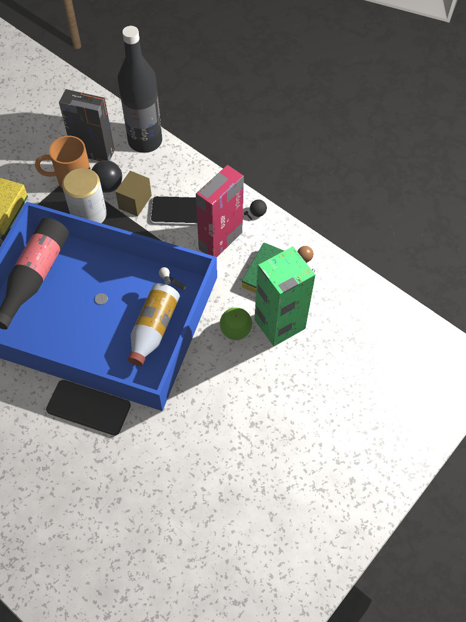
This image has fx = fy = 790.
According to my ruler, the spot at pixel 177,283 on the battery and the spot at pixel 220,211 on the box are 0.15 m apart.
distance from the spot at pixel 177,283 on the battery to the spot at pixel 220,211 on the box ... 0.15 m
